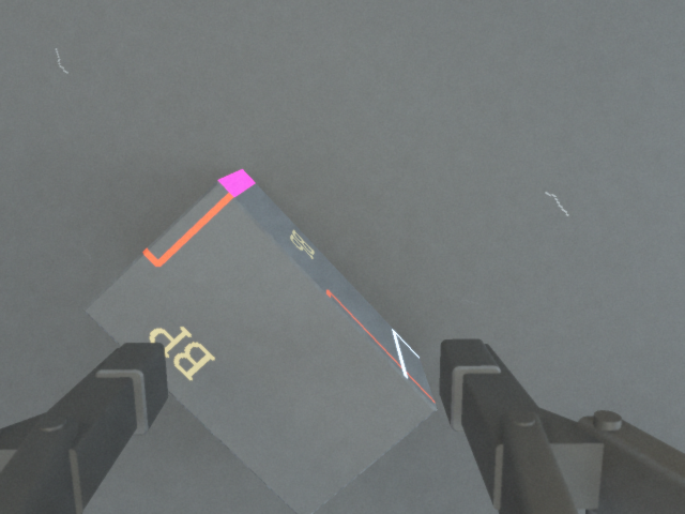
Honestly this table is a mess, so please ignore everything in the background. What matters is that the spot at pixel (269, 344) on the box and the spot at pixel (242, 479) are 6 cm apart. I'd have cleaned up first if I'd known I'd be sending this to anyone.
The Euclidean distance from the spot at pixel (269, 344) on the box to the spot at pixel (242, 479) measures 6 cm.
